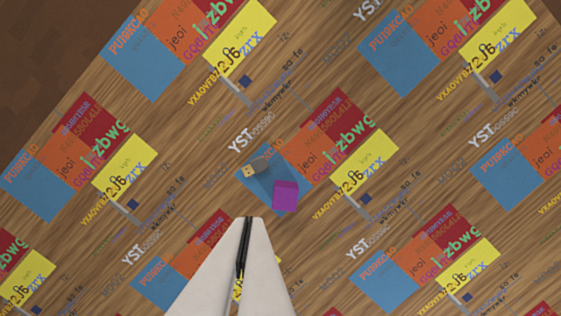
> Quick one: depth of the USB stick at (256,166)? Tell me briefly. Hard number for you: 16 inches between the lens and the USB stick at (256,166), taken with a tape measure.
It's 16 inches away.
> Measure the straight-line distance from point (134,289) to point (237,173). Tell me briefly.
9.6 inches
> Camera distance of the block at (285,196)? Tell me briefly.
15.4 inches from the camera.
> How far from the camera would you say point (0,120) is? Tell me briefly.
52 inches from the camera.
